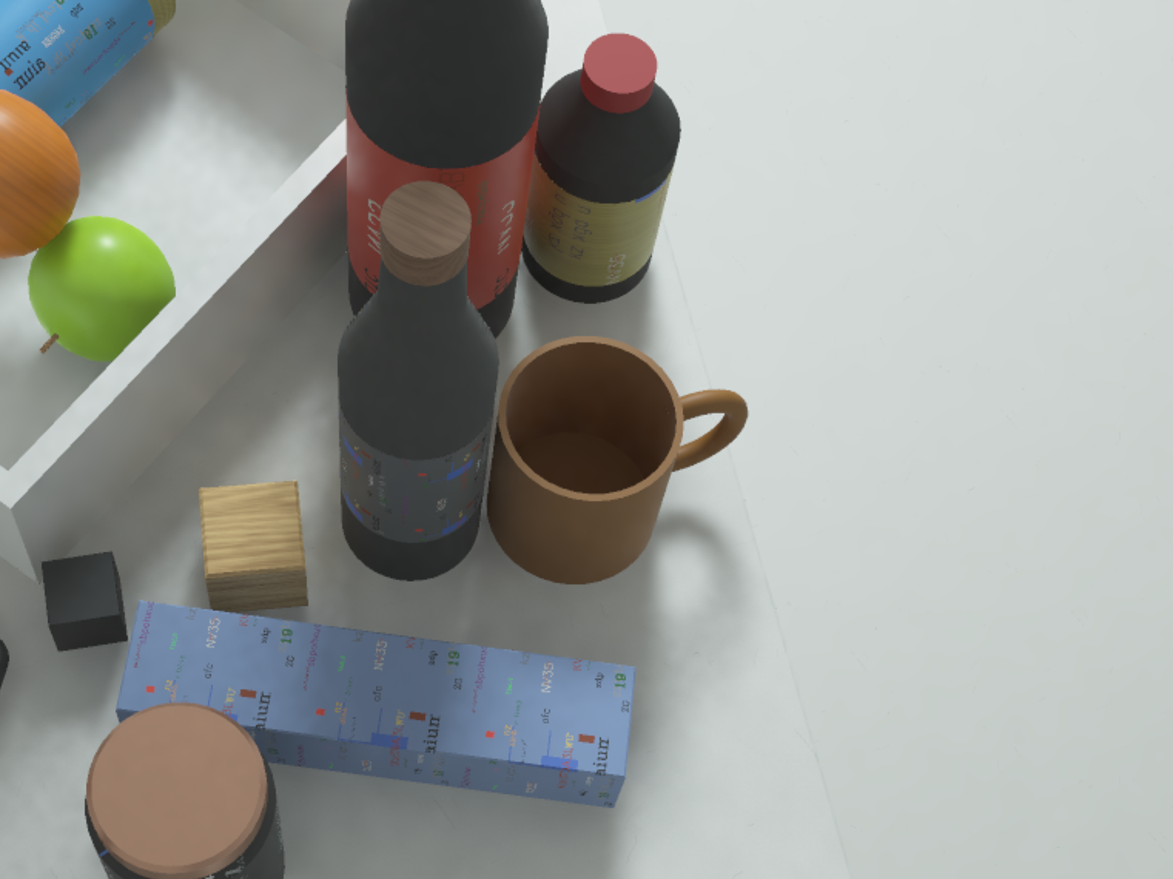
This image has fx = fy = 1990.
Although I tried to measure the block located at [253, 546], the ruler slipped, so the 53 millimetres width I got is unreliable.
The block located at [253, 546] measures 40 millimetres across.
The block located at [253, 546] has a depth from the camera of 810 millimetres.
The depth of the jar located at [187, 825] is 686 millimetres.
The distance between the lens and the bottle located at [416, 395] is 714 millimetres.
